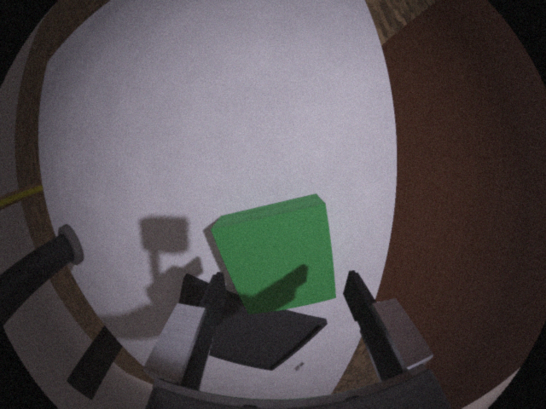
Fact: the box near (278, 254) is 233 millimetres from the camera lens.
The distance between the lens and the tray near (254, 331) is 352 millimetres.
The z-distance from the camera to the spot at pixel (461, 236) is 369 millimetres.
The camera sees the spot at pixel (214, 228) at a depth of 224 millimetres.
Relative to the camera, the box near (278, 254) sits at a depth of 233 millimetres.
